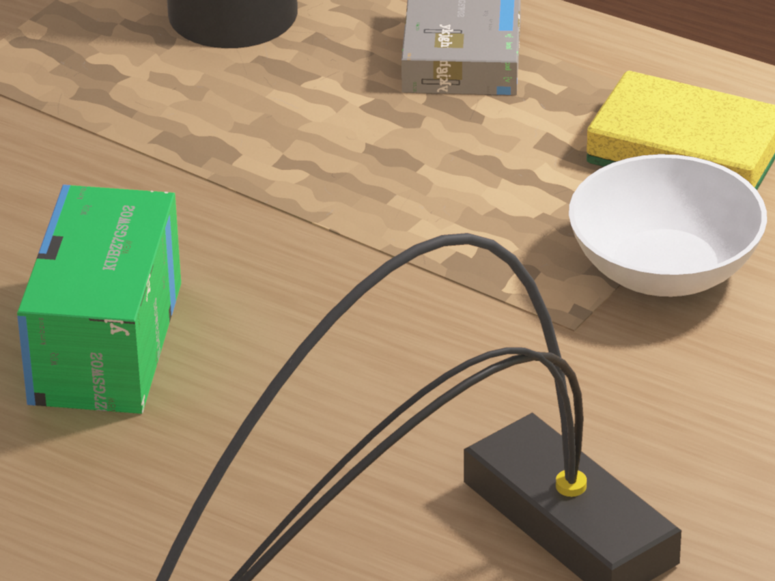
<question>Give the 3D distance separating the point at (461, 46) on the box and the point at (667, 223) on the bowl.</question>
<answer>Approx. 0.21 m</answer>
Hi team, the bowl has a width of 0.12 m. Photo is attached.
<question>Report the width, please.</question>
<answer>0.12 m</answer>
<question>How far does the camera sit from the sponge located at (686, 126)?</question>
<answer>Approx. 2.15 m</answer>
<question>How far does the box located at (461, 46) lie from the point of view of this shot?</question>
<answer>Approx. 2.22 m</answer>
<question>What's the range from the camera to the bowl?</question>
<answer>Approx. 2.1 m</answer>
